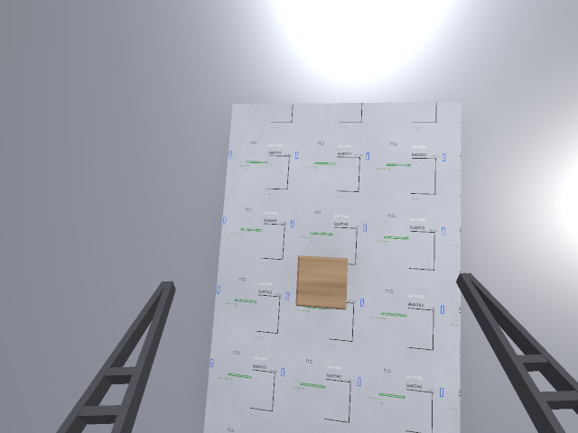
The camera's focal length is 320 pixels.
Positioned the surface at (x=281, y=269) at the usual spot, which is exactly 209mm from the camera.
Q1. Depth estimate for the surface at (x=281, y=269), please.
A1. 209mm

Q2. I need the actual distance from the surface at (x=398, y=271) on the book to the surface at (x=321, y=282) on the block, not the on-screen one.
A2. approximately 54mm

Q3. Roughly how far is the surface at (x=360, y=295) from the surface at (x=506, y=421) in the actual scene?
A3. approximately 110mm

